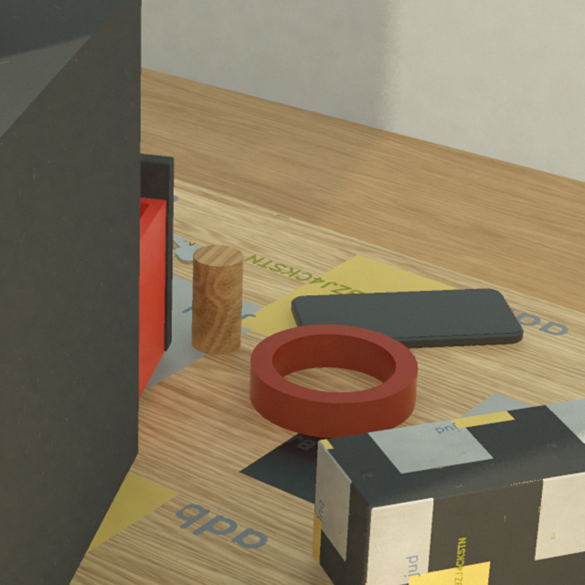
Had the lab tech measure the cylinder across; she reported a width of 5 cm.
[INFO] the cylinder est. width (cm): 5
